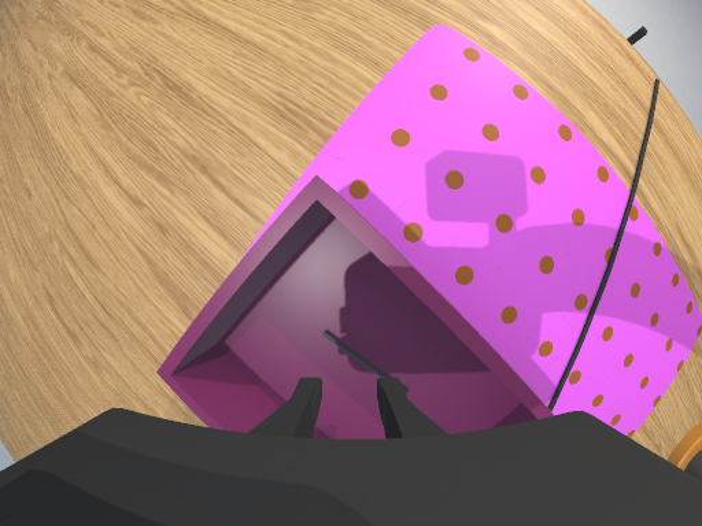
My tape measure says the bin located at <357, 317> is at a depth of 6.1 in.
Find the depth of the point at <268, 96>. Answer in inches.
Measured from the camera, the point at <268, 96> is 6 in away.
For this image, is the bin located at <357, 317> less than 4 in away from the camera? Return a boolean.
False
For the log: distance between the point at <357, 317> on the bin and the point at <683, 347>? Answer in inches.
The distance from the point at <357, 317> on the bin to the point at <683, 347> is 10.1 in.
